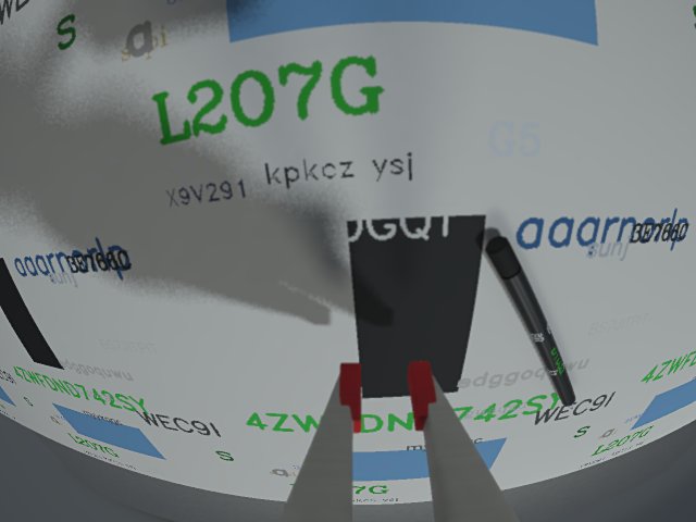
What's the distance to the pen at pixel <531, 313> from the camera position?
106 mm.

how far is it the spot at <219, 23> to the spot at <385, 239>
84 mm.

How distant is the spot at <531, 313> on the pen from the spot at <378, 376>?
67 mm.

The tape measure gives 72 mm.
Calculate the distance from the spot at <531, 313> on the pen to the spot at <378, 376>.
72 mm.

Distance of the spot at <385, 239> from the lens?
111 mm.

